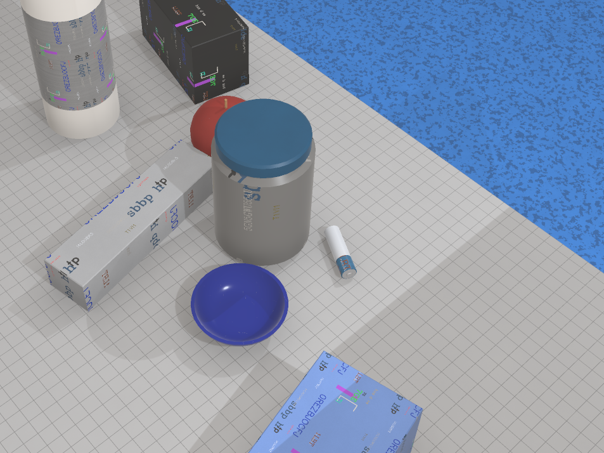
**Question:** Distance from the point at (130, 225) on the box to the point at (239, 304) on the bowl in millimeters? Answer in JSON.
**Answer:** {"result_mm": 118}

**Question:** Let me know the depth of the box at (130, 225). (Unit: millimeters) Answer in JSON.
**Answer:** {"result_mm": 828}

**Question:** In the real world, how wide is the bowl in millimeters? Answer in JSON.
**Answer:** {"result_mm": 81}

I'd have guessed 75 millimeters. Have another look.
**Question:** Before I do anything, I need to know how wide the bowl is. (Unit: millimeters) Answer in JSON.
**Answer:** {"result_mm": 81}

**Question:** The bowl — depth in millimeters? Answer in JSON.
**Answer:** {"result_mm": 810}

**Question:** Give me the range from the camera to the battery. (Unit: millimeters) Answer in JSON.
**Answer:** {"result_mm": 834}

